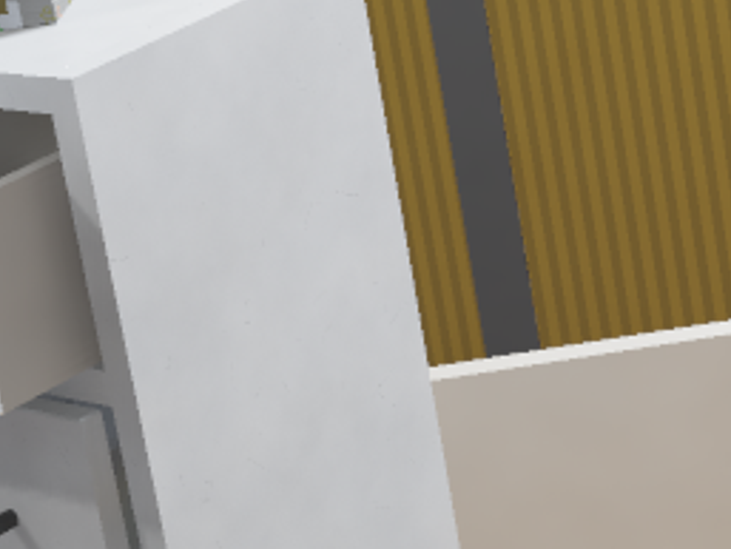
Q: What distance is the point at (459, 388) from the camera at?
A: 1.96 m
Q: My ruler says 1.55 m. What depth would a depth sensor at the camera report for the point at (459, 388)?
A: 1.55 m
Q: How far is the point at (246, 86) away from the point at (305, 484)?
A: 0.14 m
